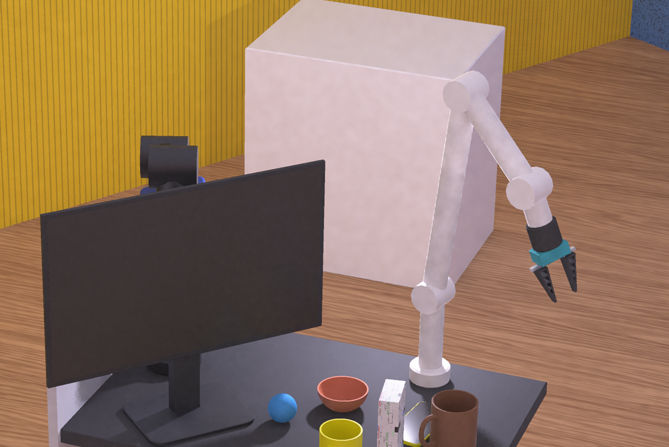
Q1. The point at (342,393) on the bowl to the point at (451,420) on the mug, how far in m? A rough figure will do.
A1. 0.3 meters

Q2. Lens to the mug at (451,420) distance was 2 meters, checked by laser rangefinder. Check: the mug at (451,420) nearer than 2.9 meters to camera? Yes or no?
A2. yes

